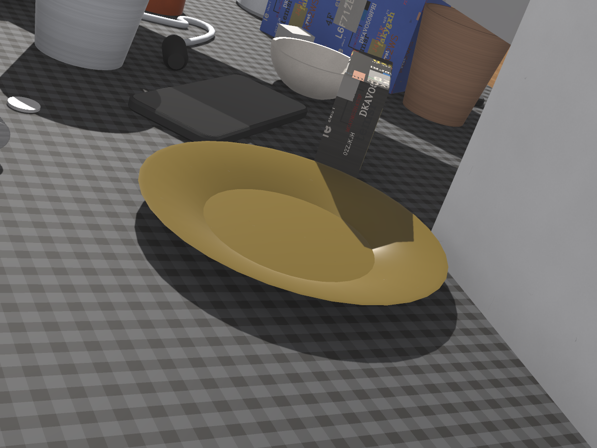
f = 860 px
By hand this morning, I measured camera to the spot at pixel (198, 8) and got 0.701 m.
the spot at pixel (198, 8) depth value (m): 0.701
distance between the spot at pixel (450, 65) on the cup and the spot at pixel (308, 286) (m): 0.323
